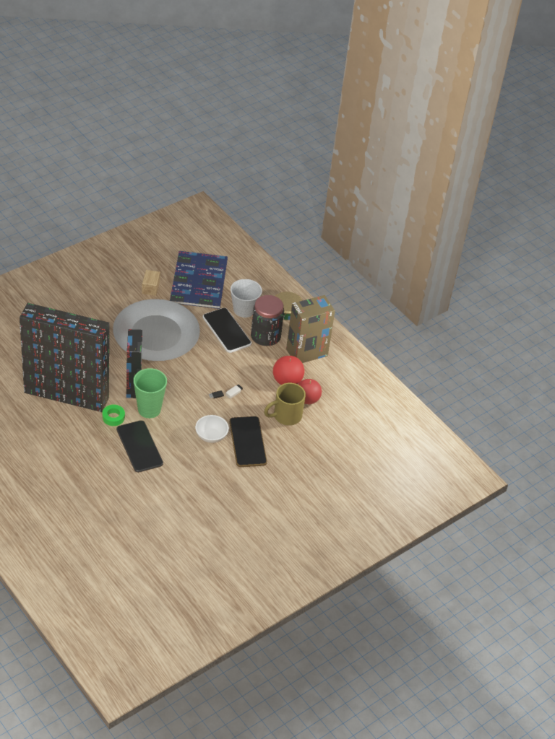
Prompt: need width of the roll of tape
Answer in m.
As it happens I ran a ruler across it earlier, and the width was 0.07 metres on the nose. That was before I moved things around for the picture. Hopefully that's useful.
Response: 0.07 metres.

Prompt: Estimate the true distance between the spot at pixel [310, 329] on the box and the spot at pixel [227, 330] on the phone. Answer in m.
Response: About 0.34 metres.

